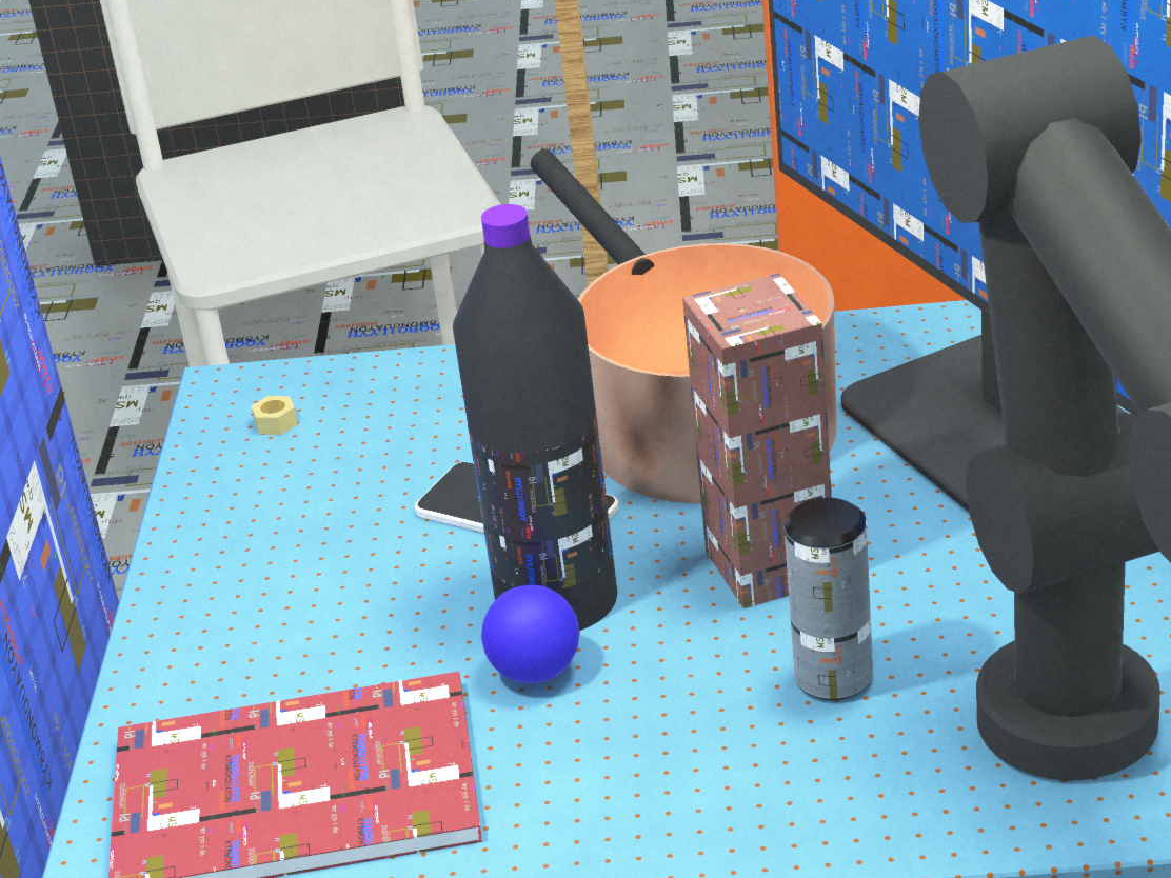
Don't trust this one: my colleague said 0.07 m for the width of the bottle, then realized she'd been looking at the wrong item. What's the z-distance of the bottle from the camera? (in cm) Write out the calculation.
Real size ≈ 8.6 cm
Edges: (468, 426), (595, 410)
Apparent size = sqrt((595 - 468)^2 + (426 - 410)^2) = 128 px
Focal length ≈ 2330 px
Distance = focal length * real size / apparent size = 2330 * 8.6 / 128 = 156.5 cm
